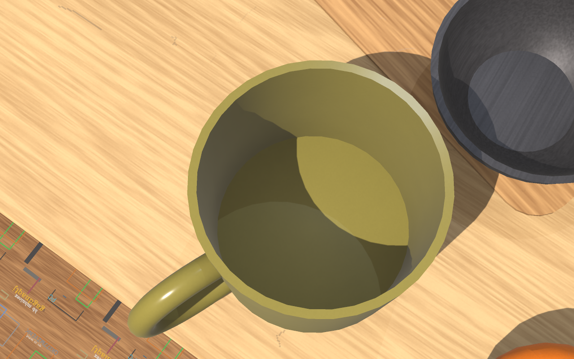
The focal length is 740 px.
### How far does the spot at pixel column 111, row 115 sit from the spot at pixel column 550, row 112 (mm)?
About 193 mm.

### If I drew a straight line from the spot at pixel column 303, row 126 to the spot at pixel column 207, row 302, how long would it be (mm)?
I get 82 mm.

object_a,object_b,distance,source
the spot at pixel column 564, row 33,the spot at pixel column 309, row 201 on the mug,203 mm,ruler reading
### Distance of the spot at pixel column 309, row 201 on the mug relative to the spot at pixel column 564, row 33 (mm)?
The answer is 203 mm.

